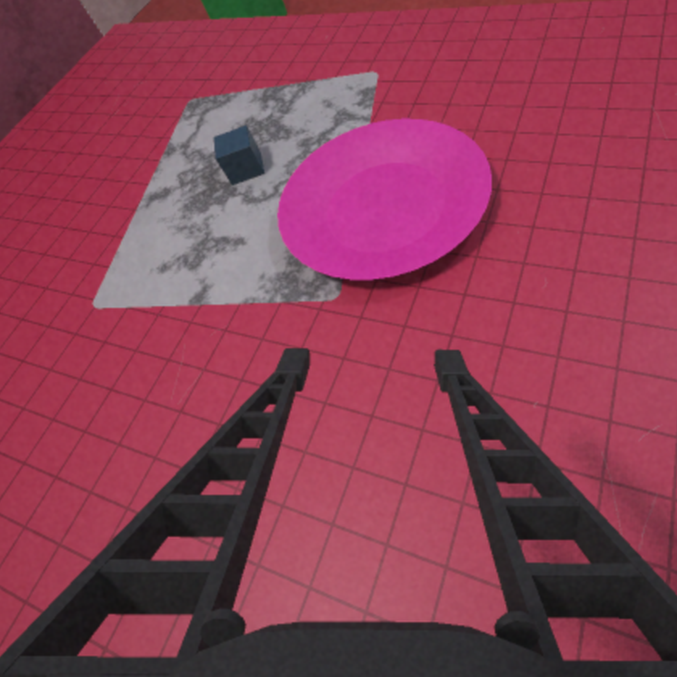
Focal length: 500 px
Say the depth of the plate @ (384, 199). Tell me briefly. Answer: The plate @ (384, 199) sits 472 mm from the camera.
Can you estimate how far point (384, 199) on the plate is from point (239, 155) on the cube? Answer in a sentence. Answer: The direct distance between point (239, 155) on the cube and point (384, 199) on the plate works out to 167 mm.
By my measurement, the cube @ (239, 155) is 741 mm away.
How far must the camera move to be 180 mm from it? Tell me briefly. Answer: Going by the figure you gave, it's 561 mm.
